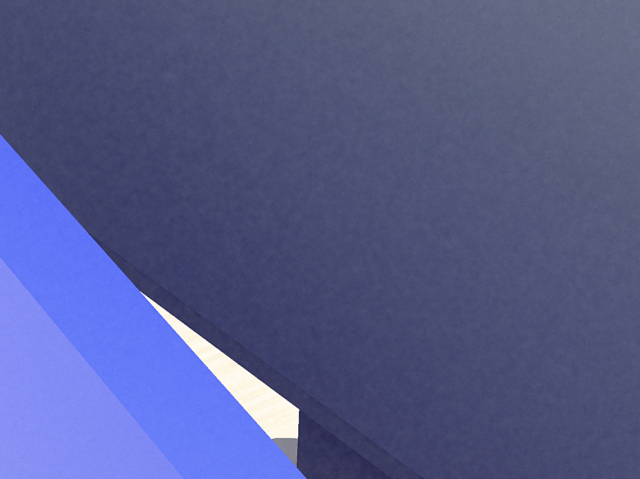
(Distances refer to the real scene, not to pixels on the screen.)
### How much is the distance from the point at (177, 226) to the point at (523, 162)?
17.8 cm

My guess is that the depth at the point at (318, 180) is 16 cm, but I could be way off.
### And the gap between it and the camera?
60.6 cm

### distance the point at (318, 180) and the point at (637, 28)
15 cm

